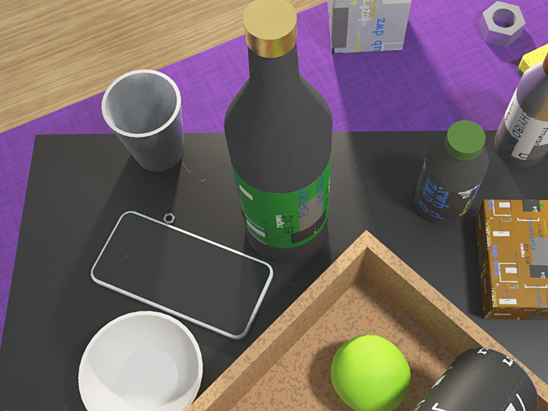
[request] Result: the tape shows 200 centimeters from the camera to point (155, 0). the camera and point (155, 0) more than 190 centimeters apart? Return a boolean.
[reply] true
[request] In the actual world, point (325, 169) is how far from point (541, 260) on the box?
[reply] 25 centimeters
